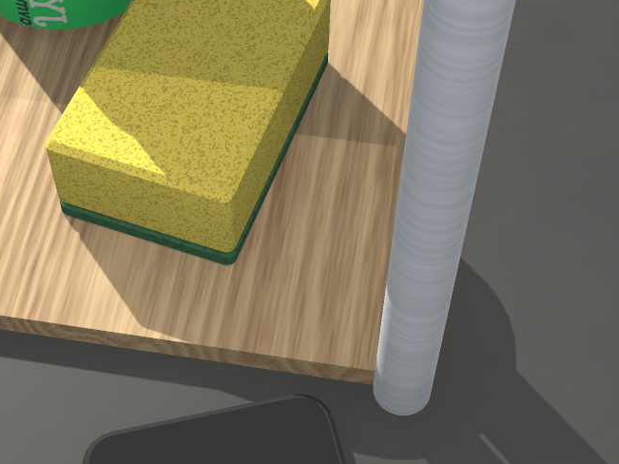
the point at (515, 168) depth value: 40.6 cm
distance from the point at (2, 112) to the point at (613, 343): 20.7 cm
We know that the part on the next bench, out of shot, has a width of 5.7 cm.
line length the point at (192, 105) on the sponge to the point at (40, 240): 6.4 cm
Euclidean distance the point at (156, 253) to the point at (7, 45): 10.3 cm
